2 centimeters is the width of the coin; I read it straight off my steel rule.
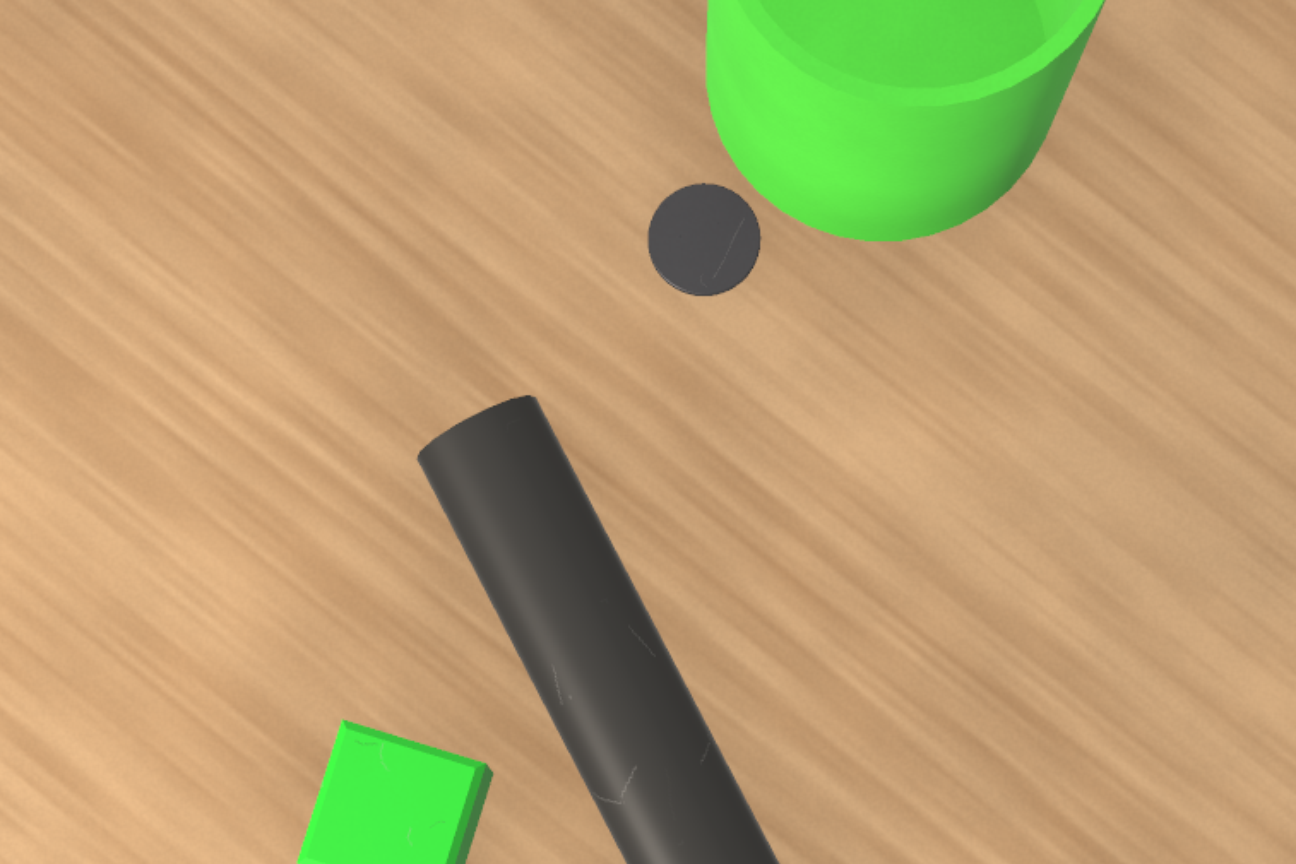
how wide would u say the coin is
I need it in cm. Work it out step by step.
Real size: about 2.0 cm (given)
Answer: 2.0 cm
